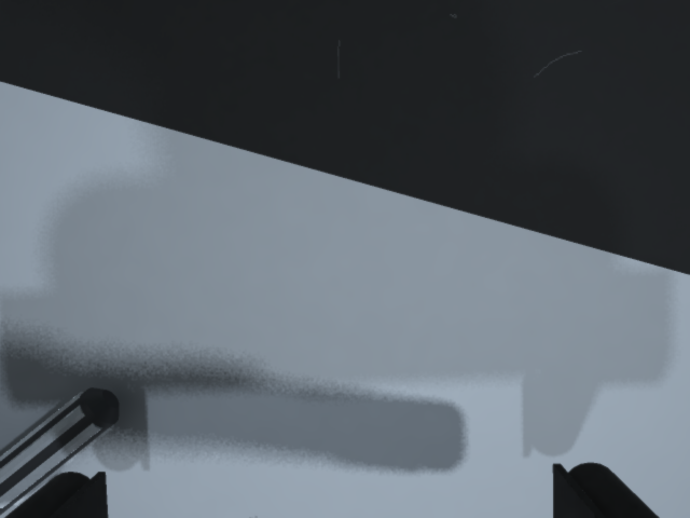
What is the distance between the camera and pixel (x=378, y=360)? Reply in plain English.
16 centimeters.
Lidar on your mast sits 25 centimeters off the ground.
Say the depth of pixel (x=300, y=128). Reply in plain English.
Estimated at 16 centimeters.
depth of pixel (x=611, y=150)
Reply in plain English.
Pixel (x=611, y=150) sits about 16 centimeters away.
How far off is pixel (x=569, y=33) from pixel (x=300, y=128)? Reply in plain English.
~8 centimeters
